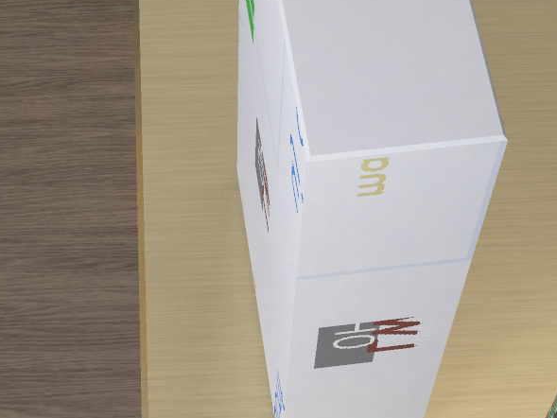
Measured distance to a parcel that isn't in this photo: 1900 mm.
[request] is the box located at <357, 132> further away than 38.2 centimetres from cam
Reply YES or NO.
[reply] NO
